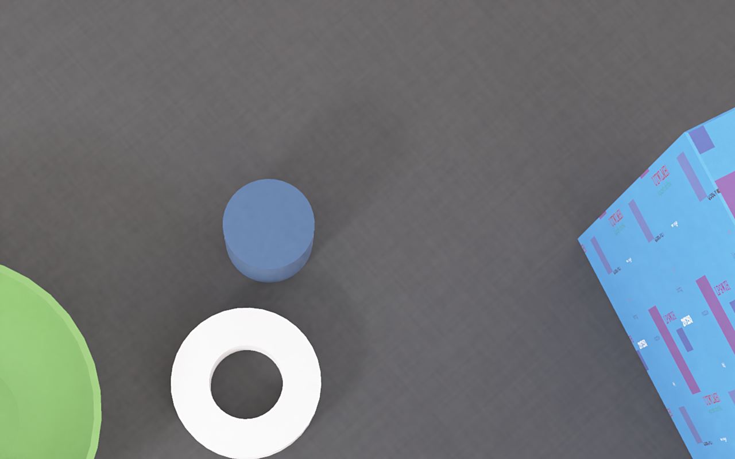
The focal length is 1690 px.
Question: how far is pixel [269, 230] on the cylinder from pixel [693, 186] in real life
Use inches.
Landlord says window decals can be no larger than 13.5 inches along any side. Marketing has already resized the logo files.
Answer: 8.2

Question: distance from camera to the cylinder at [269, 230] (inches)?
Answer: 28.3

